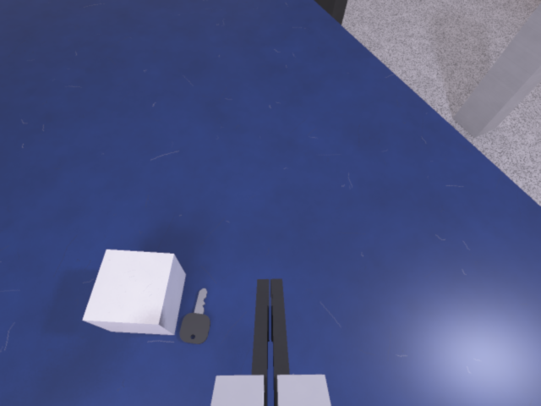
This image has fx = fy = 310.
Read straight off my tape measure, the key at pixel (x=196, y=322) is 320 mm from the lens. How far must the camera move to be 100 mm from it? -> 220 mm
